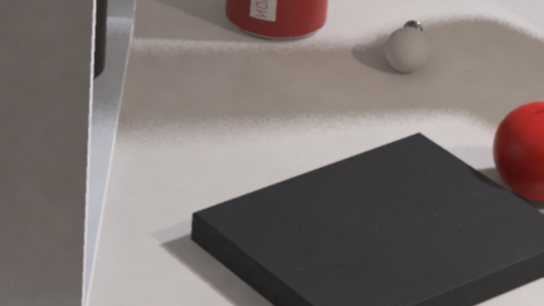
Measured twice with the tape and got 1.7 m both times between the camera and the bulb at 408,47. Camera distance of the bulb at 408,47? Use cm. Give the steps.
Depth = 170.0 cm (from the question)
No estimate is needed, so the answer is 170.0 cm.
